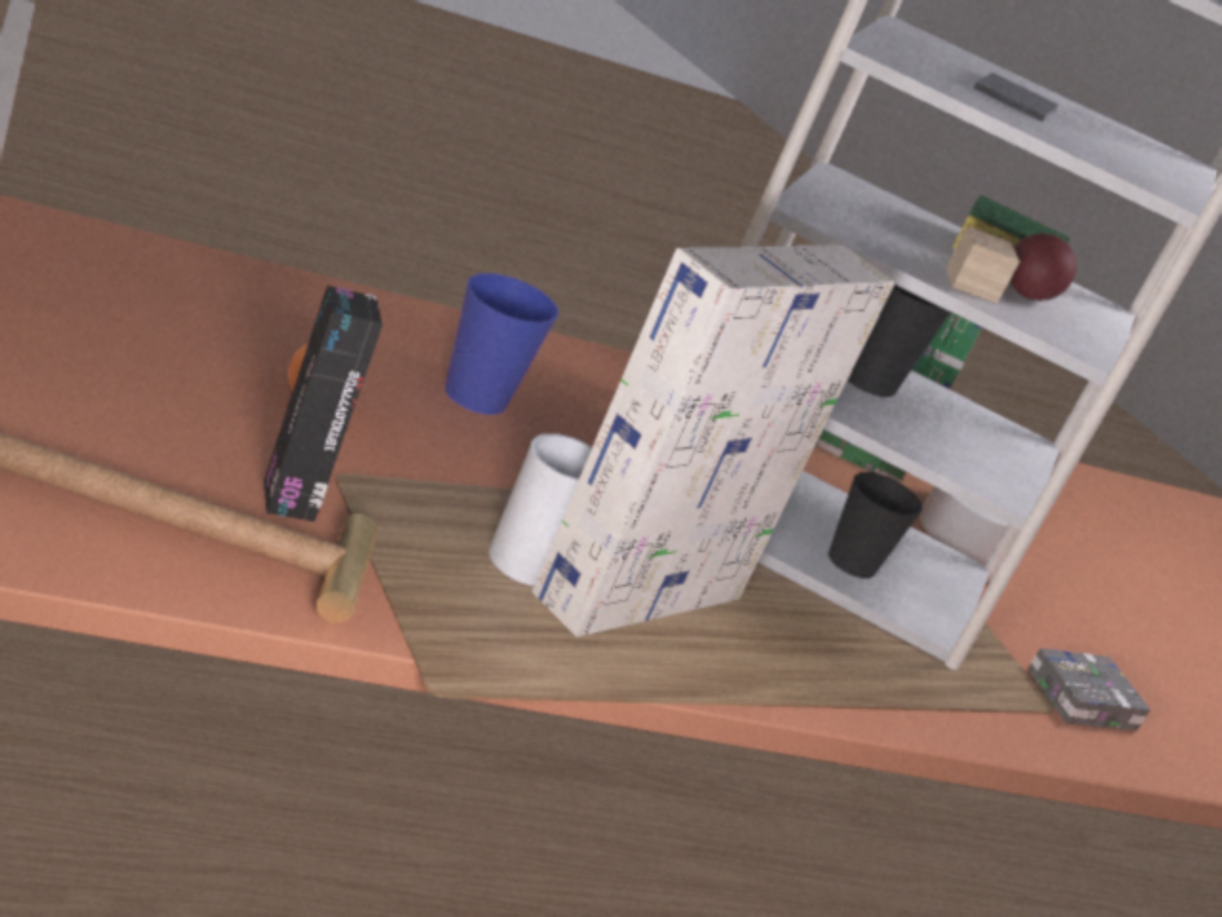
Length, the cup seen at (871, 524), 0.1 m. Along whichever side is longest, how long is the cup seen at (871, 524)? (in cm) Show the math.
True size = 10.0 cm (from the question)
So the length is 10.0 cm.
